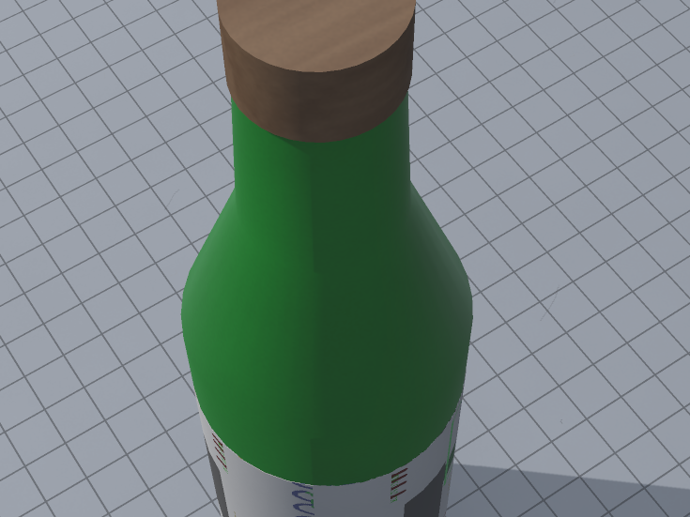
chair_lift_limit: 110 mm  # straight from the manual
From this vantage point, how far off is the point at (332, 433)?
Roughly 276 mm.
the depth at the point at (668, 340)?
Roughly 445 mm.
